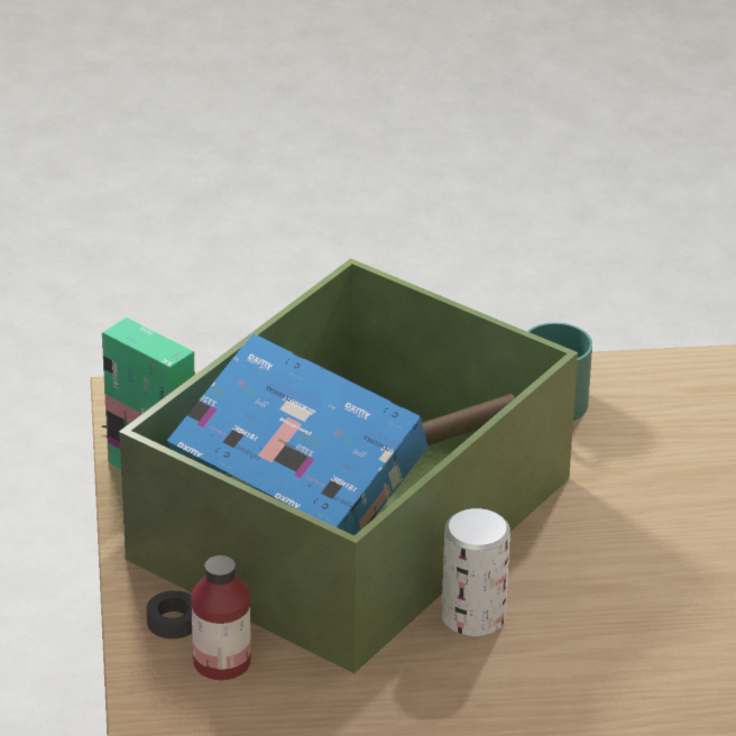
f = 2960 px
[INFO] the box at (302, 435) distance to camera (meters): 3
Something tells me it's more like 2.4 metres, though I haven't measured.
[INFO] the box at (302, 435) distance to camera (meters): 3
